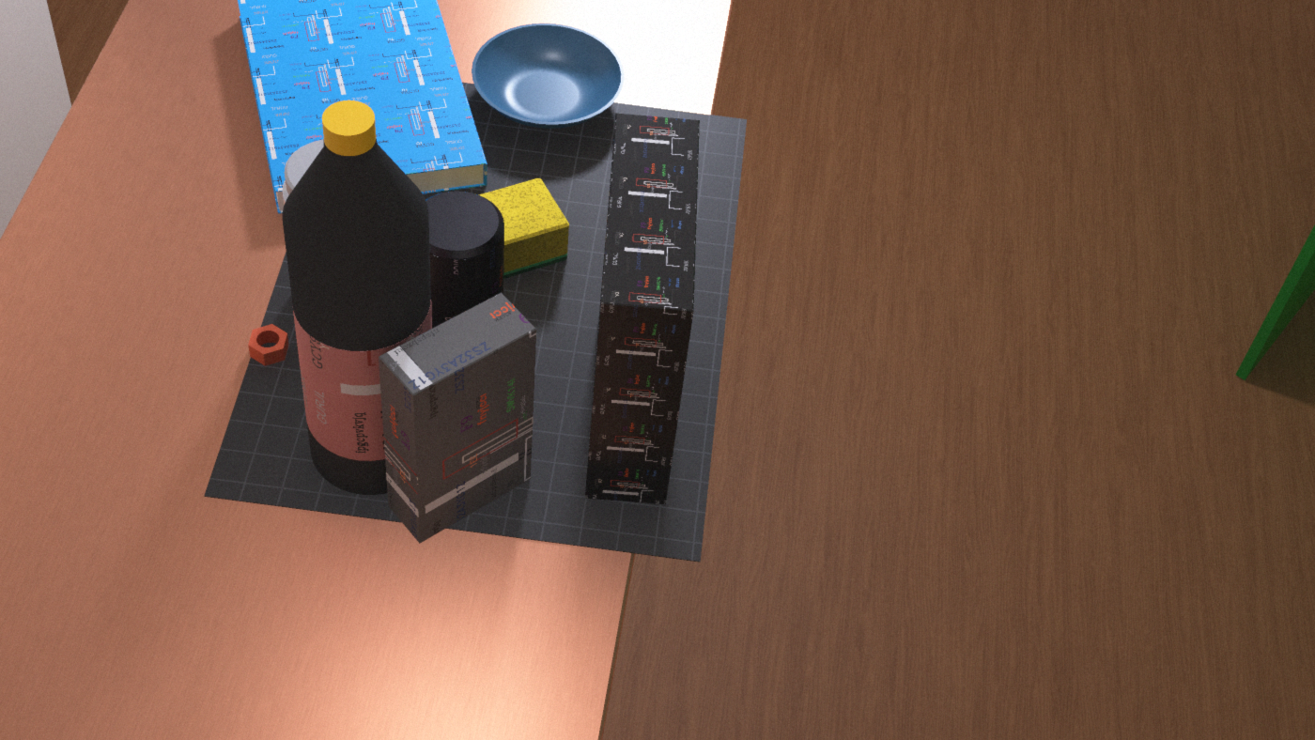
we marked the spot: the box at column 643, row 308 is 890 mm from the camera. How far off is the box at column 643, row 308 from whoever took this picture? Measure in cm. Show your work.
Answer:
Depth: about 89.0 cm (as stated)
Answer: 89.0 cm
